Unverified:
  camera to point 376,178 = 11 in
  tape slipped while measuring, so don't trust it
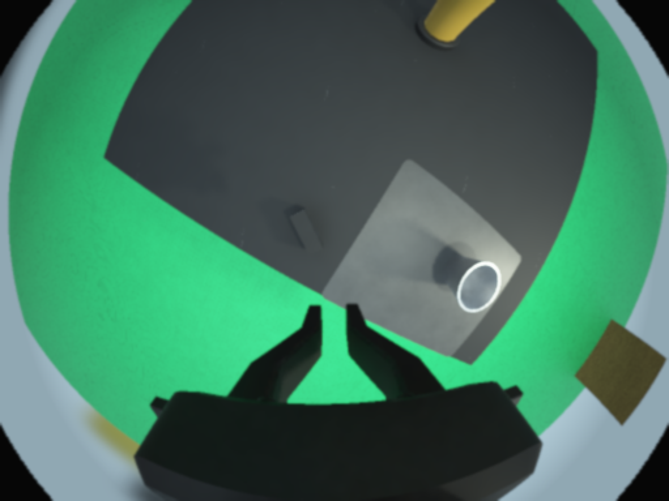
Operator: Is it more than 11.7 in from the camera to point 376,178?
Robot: yes
